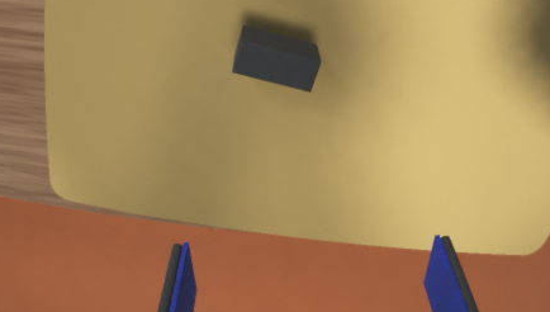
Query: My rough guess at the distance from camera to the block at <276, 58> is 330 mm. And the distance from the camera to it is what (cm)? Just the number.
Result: 28
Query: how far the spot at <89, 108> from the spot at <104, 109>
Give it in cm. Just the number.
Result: 1.1
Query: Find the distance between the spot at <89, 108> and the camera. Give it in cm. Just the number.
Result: 32.9
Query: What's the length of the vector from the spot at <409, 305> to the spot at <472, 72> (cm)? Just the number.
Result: 142.6
